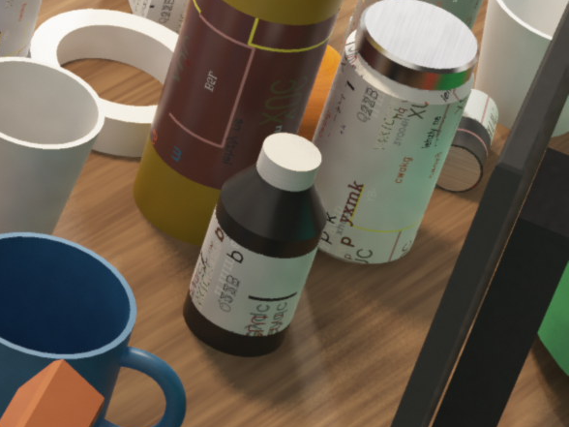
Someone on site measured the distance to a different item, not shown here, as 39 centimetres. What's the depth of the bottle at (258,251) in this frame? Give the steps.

True size ≈ 5.4 cm
Endpoints: (209, 227), (311, 261)
Size in the image = √((311 - 209)² + (261 - 227)²) = 108 px
Focal length ≈ 2800 px
Distance from the camera = focal length × true size / size in the image = 2800 × 5.4 / 108 = 140.0 cm
